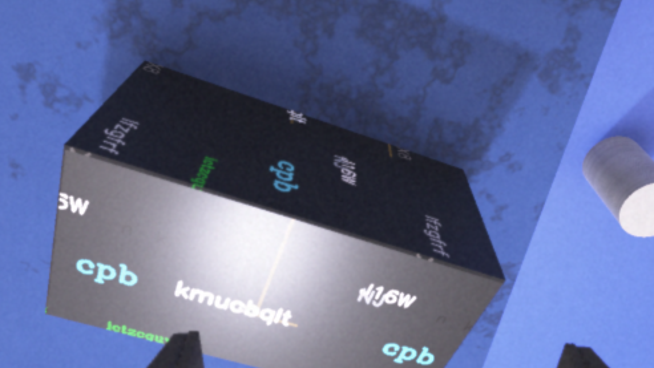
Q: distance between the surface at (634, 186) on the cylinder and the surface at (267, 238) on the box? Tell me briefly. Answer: Estimated: 0.127 m.
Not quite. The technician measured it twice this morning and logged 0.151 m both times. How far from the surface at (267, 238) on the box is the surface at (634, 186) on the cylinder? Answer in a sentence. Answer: I'll go with the given 0.151 m.
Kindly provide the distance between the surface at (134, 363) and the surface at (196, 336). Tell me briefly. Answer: 0.227 m
